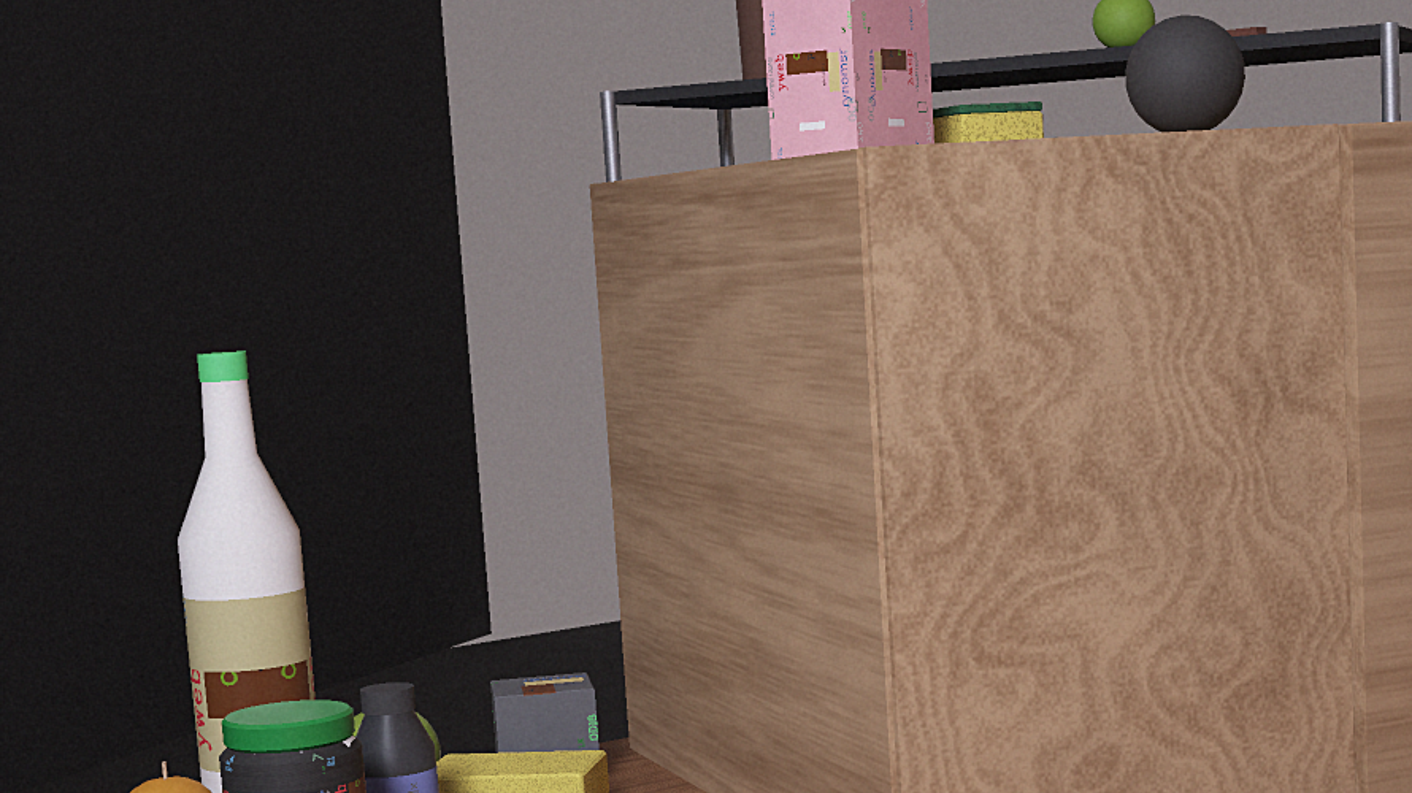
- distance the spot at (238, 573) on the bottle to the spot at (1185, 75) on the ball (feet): 2.1
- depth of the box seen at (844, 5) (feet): 4.9
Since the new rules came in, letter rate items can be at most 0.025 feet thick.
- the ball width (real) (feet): 0.2
